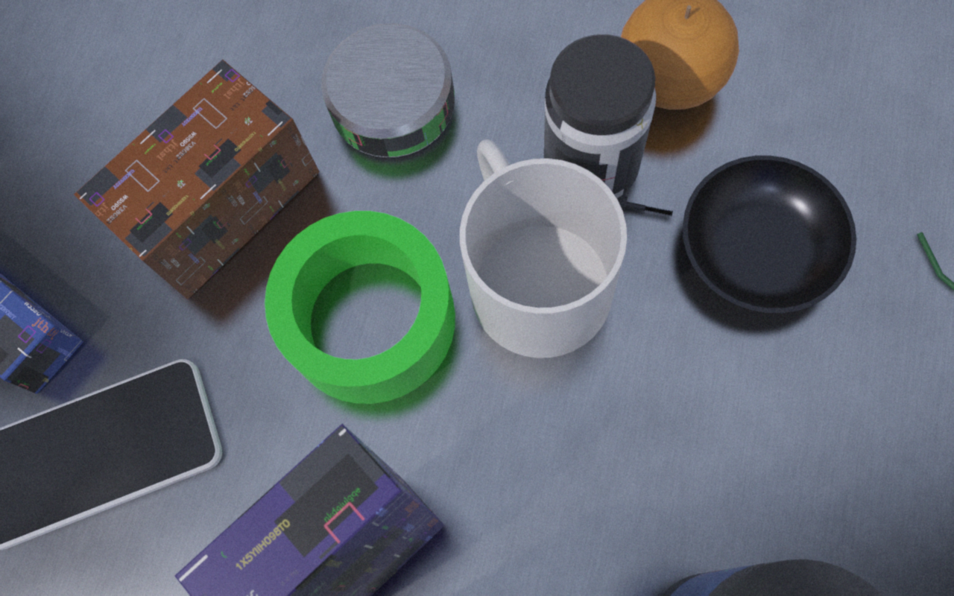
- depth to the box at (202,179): 53.4 centimeters.
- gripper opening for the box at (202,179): 11.9 centimeters.
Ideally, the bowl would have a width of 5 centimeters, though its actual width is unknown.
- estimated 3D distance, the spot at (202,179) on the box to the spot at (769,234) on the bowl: 34.7 centimeters.
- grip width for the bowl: 10.3 centimeters.
